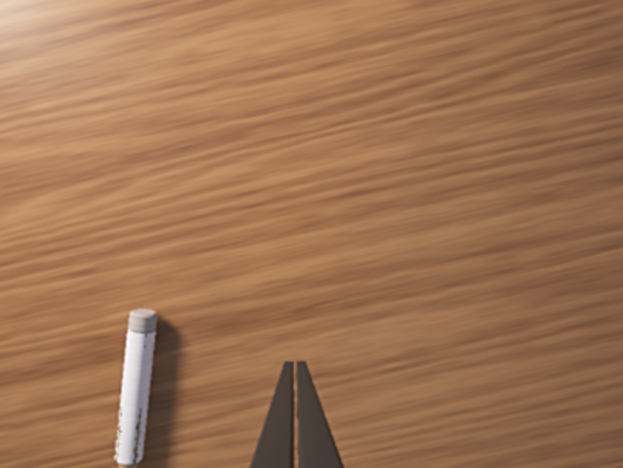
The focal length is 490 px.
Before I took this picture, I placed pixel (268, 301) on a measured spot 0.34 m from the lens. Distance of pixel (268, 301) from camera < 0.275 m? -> no
